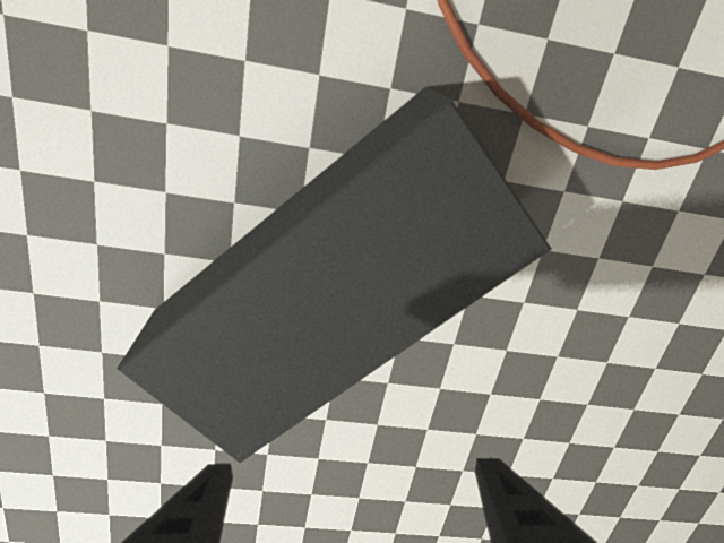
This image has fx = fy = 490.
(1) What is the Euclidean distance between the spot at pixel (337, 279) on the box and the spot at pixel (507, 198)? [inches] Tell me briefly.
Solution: Just about 2.2 in.
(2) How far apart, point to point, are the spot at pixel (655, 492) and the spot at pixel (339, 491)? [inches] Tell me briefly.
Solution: Roughly 6.7 in in a straight line.
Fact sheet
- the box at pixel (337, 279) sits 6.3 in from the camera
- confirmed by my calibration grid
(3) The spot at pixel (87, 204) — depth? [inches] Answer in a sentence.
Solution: The camera is 7.4 in from the spot at pixel (87, 204).
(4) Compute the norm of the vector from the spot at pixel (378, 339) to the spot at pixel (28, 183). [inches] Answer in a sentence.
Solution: It comes to 5.6 in.
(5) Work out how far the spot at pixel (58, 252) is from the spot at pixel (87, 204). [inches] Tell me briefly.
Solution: Straight line: 1 in.
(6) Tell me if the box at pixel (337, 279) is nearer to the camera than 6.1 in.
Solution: no
